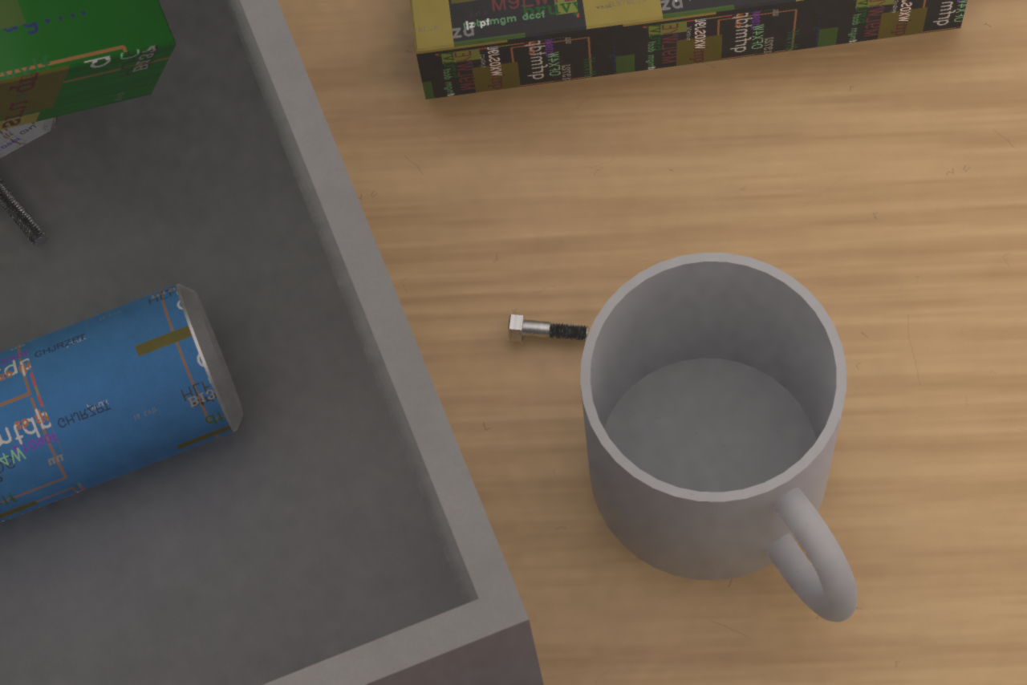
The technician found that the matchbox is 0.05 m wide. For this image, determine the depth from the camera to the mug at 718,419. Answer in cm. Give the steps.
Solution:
True size ≈ 7.8 cm
Edges: (586, 446), (837, 434)
Apparent size = √((837 - 586)² + (446 - 434)²) = 251 px
Focal length ≈ 2330 px
Depth = focal length × true size / apparent size = 2330 × 7.8 / 251 = 72.4 cm
